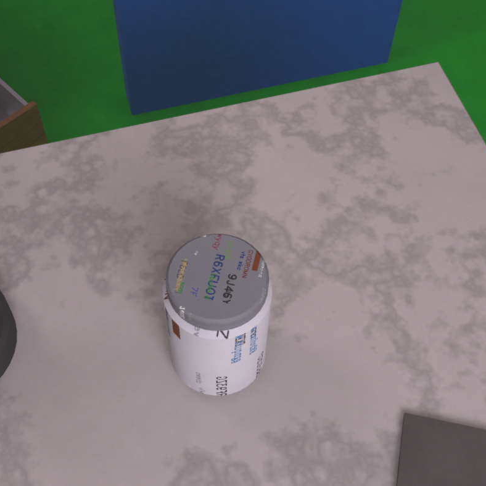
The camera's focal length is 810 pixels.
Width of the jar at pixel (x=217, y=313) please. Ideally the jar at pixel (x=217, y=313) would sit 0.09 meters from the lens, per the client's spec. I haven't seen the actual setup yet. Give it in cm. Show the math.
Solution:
Distance from the camera ≈ 55.3 cm
Edges: (165, 314), (269, 314)
Size in the image = 269 - 165 = 104 px
Actual size = distance from the camera * size in the image / focal length = 55.3 * 104 / 810 = 7.1 cm
